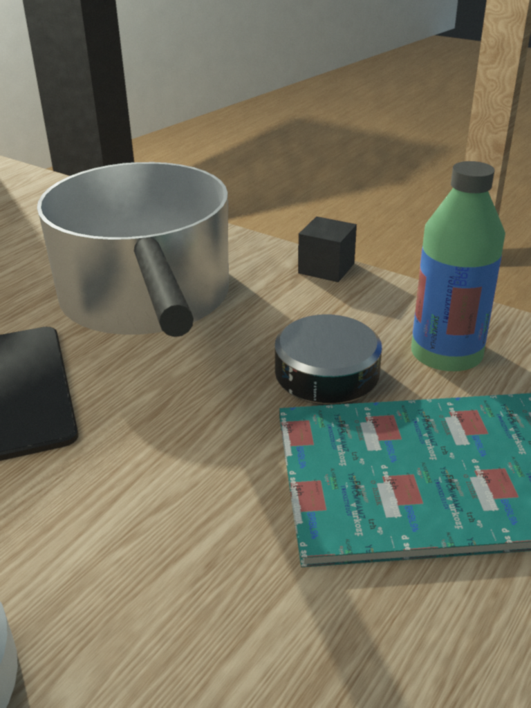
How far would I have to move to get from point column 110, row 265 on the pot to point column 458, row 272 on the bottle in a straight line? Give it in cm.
28.2
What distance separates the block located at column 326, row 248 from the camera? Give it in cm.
74.3
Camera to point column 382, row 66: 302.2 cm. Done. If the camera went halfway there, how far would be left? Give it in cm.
151.1
